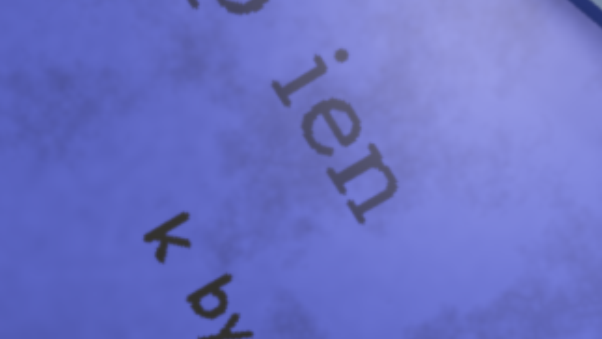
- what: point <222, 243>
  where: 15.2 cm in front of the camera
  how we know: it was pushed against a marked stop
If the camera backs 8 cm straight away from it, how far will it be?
23.2 cm

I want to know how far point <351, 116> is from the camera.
14.6 cm

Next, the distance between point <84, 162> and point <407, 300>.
6.5 cm

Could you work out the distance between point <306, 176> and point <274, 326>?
3 cm

